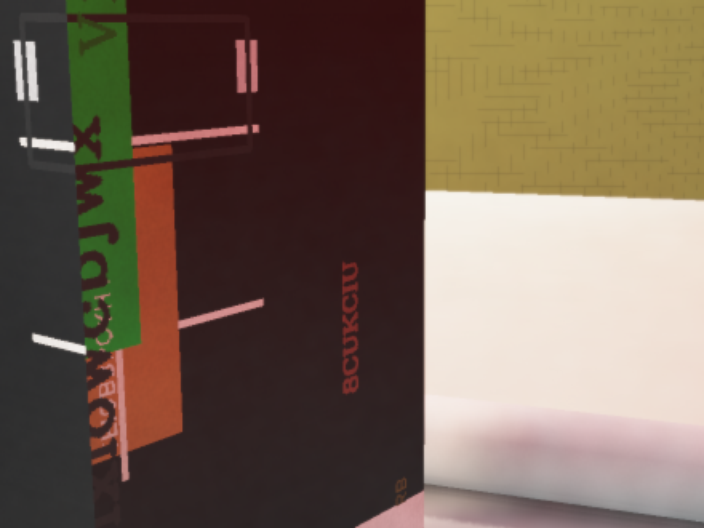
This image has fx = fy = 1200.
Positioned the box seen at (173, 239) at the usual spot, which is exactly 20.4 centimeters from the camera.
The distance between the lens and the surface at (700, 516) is 29.9 centimeters.
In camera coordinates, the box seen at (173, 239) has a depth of 20.4 centimeters.
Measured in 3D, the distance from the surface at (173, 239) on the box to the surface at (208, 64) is 3 centimeters.
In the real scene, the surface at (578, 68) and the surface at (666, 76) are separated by 22.6 centimeters, point to point.
